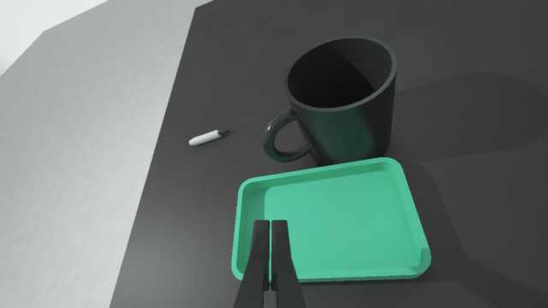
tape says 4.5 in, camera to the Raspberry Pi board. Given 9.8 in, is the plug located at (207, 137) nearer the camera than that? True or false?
False.

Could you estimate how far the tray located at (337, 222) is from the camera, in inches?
About 7.9 in.

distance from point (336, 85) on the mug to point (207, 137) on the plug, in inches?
6.4 in

